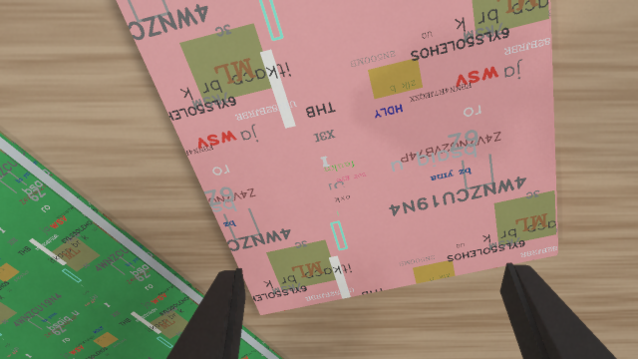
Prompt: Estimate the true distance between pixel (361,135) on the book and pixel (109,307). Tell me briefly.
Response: About 151 mm, straight-line.

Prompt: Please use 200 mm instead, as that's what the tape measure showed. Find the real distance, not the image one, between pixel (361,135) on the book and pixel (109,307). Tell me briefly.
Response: It comes to 200 mm.

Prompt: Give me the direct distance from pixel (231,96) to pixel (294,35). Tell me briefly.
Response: 44 mm

